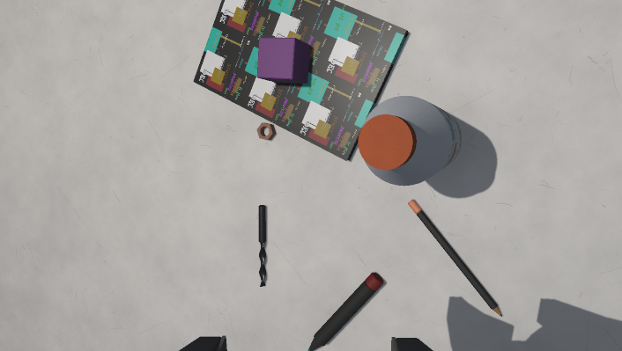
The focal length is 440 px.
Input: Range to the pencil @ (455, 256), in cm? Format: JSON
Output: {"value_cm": 39.3}
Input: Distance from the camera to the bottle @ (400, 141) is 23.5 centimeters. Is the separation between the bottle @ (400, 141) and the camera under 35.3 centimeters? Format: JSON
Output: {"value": true}
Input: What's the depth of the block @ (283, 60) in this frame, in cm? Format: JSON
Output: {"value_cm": 39.8}
